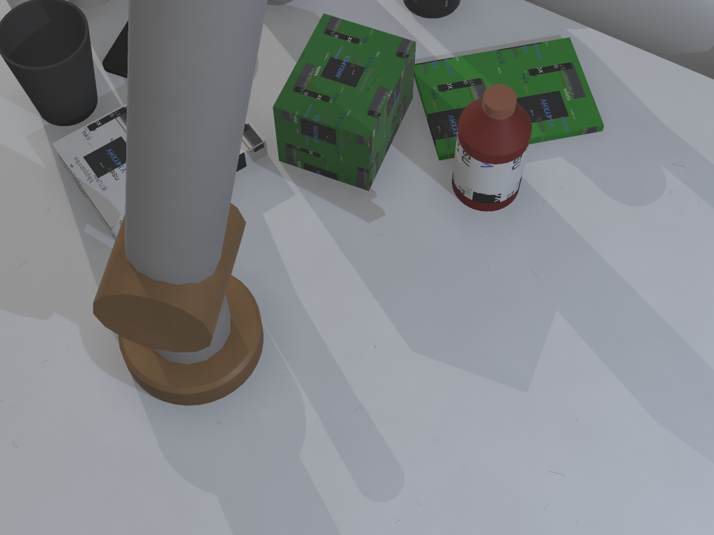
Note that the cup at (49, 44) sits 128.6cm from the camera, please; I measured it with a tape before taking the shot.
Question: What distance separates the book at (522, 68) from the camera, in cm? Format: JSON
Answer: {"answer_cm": 132.5}

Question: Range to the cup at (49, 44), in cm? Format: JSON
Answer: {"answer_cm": 128.6}

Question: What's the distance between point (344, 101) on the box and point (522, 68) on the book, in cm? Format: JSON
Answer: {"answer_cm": 25.1}

